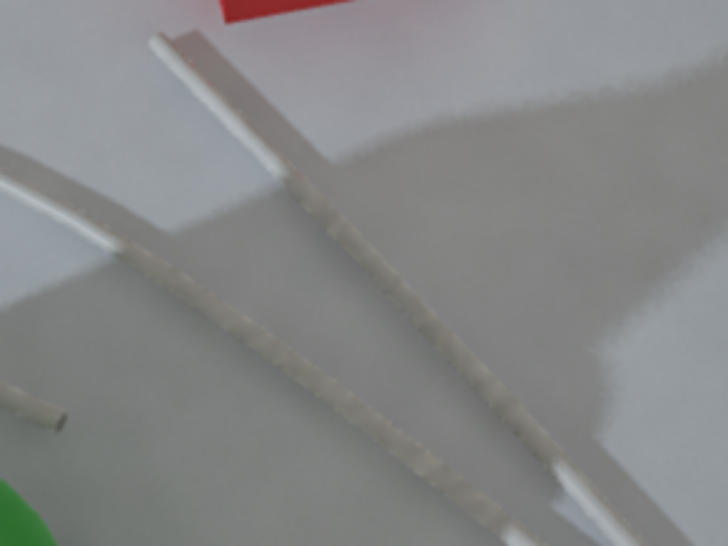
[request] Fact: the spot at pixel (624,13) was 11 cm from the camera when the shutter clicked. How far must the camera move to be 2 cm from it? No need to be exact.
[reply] That comes to 9 cm.
